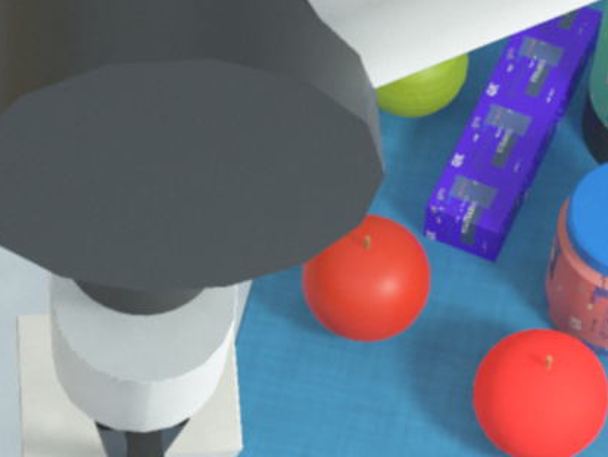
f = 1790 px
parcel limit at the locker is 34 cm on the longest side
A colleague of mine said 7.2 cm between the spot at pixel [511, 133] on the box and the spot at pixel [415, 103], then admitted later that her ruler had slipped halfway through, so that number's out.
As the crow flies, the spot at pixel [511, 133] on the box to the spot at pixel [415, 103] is 6.1 cm.
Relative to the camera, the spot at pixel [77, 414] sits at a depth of 67.1 cm.
